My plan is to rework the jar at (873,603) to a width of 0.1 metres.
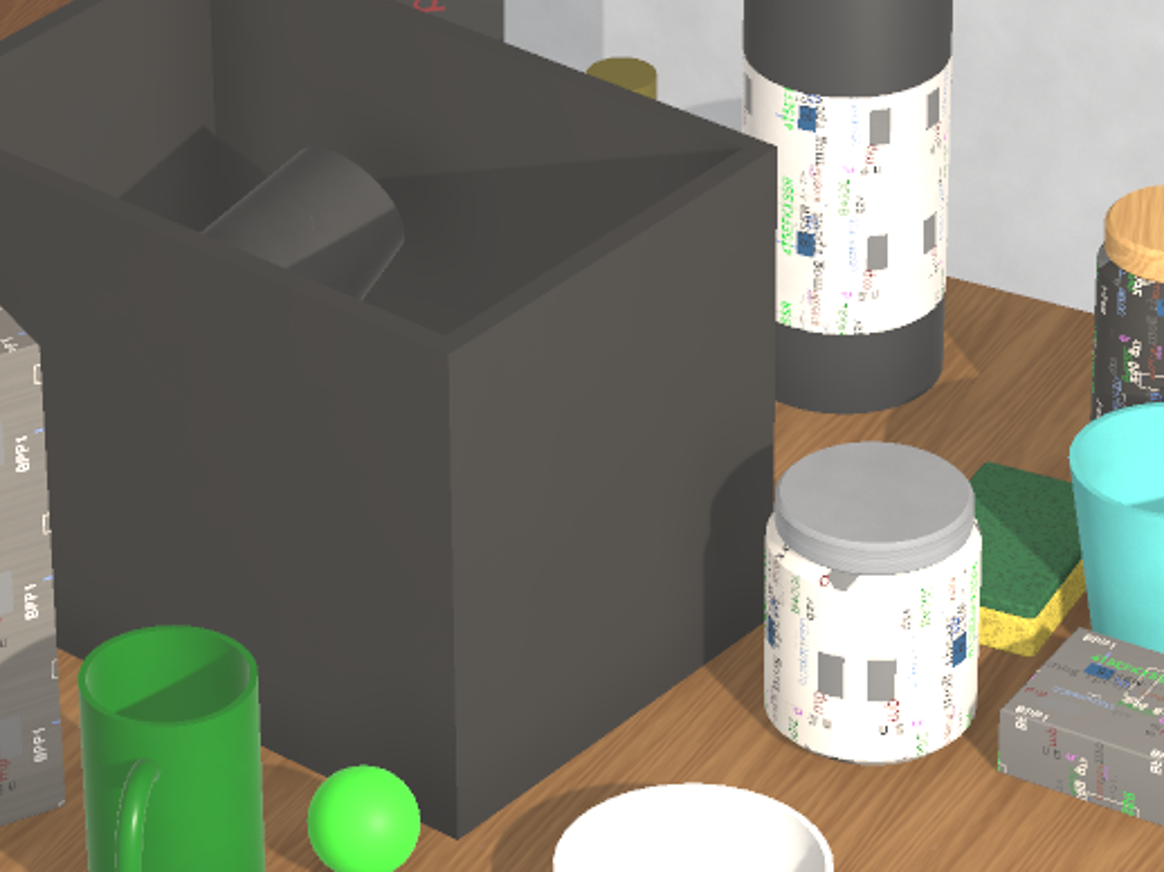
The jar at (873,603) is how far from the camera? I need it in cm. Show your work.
True size: about 8.3 cm
Opposite edges: (765, 603), (978, 603)
Size in pixels = 978 - 765 = 213 px
Focal length: about 6210 px
Depth = focal length * true size / size in pixels = 6210 * 8.3 / 213 = 242.0 cm
